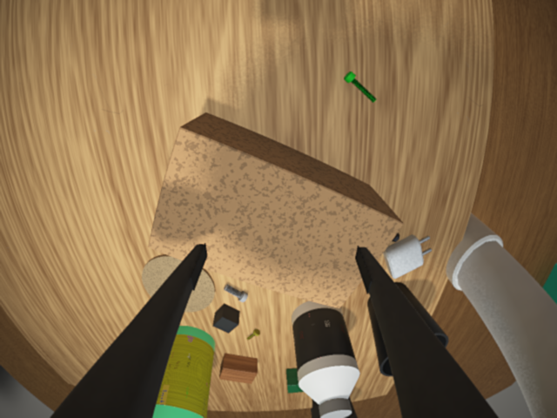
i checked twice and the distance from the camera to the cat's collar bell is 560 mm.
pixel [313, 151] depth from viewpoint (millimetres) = 220
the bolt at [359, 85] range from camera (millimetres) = 190
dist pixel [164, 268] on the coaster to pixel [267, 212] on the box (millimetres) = 166
